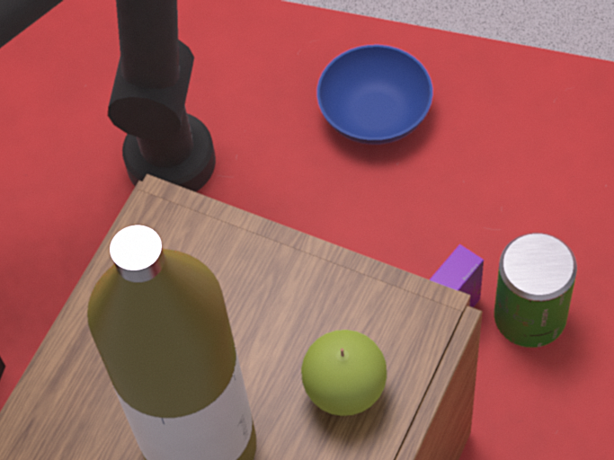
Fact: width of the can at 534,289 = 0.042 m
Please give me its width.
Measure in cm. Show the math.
Physical size ≈ 4.2 cm (as stated)
No estimate is needed, so the answer is 4.2 cm.
